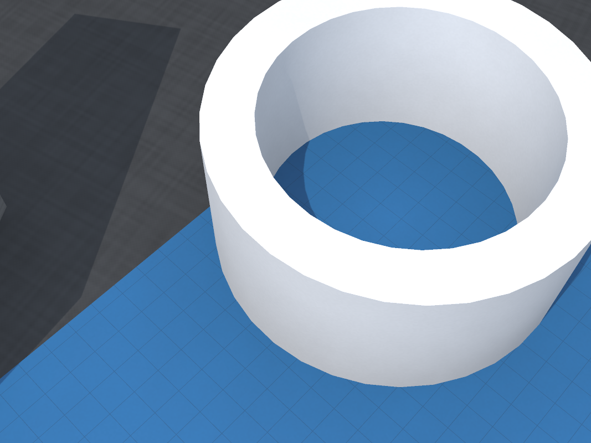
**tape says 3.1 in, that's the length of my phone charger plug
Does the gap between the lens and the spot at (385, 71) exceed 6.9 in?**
Yes.

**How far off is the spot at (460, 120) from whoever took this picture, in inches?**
About 9.4 in.

